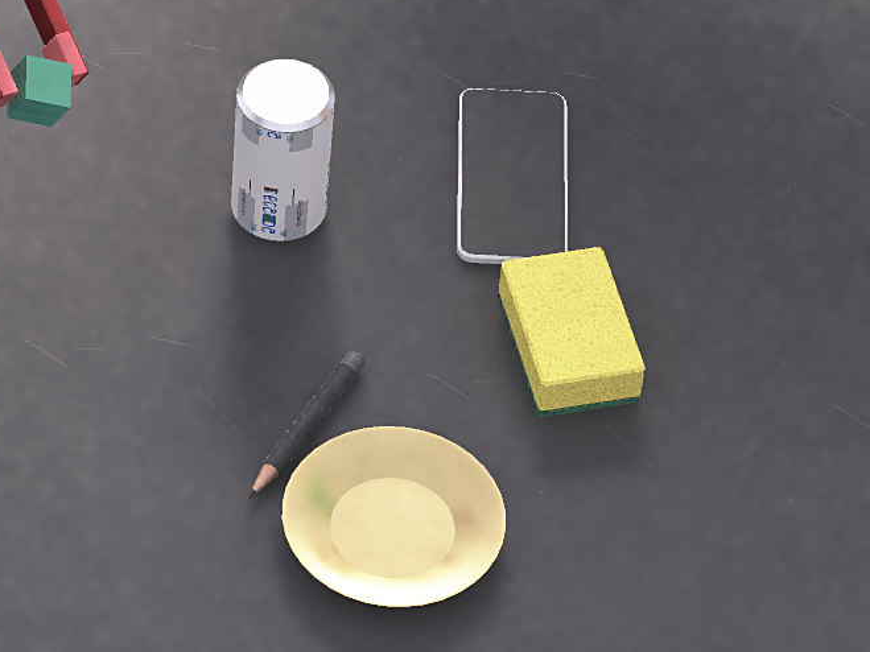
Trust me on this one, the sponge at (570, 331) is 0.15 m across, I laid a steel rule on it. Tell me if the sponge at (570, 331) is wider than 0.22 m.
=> no
